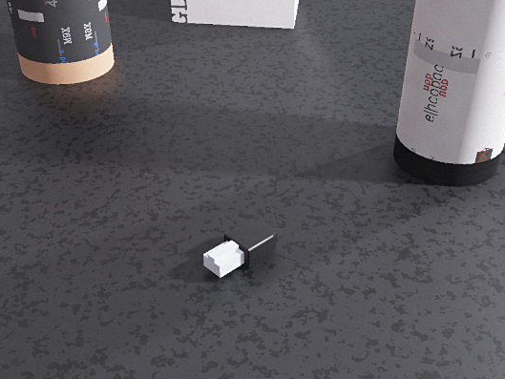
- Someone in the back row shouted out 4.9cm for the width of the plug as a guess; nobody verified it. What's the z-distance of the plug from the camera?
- 32cm.
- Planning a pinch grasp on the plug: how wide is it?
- 1.9cm.
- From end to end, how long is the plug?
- 3.8cm.
